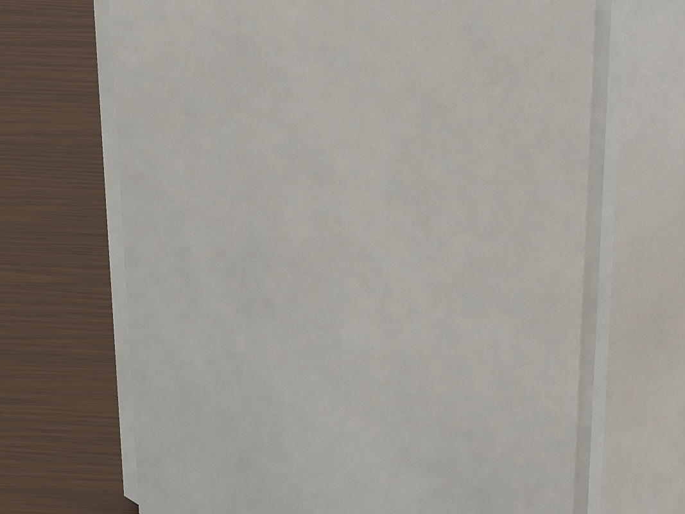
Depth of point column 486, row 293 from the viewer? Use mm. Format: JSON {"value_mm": 502}
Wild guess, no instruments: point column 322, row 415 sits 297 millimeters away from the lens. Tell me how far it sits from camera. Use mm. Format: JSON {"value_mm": 560}
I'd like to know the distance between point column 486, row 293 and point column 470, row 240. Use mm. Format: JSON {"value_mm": 12}
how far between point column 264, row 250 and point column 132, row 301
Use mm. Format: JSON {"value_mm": 63}
